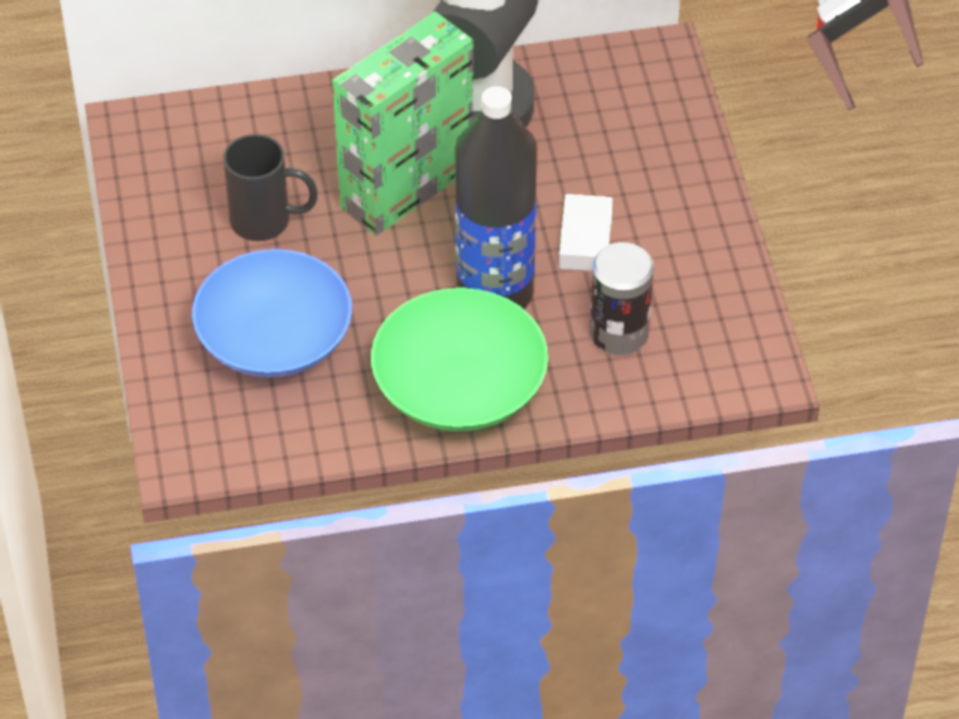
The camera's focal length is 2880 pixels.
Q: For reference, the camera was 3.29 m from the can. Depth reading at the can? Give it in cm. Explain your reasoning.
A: Distance ≈ 329.0 cm (your figure)
There's nothing to calculate: the depth is 329.0 cm.
